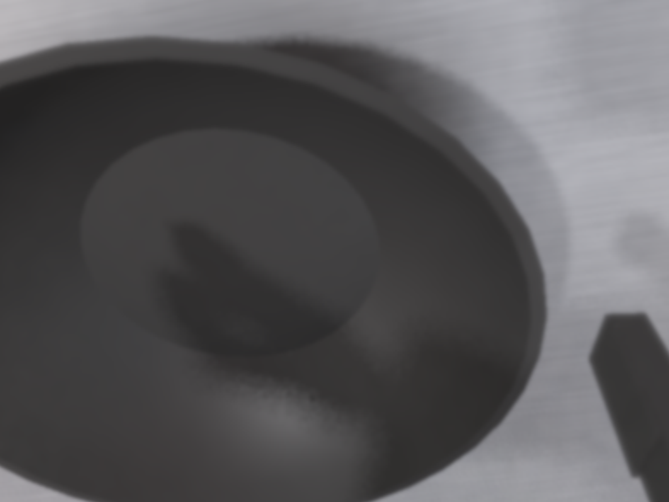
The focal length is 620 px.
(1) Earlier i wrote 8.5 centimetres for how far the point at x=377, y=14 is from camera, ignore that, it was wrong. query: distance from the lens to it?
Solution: 11.4 centimetres
